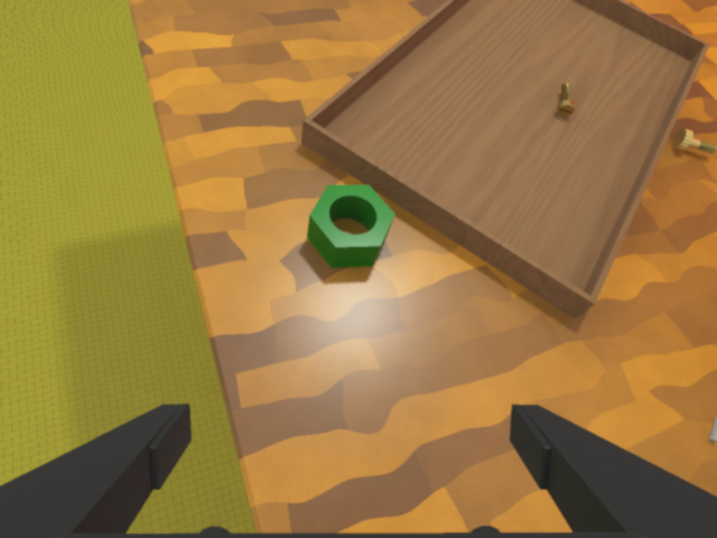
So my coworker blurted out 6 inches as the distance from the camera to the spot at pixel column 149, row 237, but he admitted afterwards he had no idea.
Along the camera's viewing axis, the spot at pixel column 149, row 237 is 41 inches out.
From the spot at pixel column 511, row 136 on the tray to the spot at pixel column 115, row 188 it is 40 inches.
